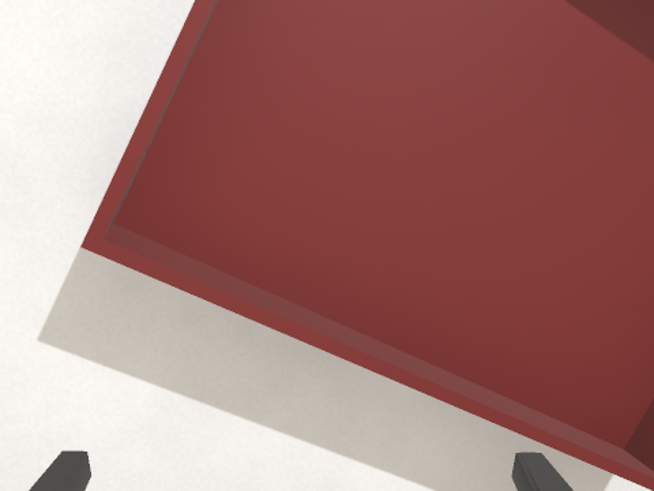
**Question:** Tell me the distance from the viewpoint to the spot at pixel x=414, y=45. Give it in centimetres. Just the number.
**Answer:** 11.5

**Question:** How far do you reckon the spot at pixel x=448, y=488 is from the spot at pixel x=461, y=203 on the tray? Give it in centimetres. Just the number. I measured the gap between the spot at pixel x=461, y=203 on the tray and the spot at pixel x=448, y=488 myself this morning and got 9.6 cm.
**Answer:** 9.6

